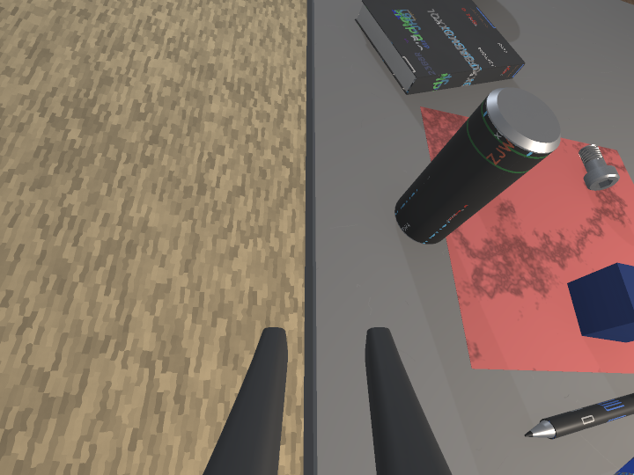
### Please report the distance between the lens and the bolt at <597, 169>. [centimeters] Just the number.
42

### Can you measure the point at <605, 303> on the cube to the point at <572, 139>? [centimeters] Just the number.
25

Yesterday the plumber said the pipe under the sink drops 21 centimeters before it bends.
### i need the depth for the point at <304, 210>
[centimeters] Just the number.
106.8

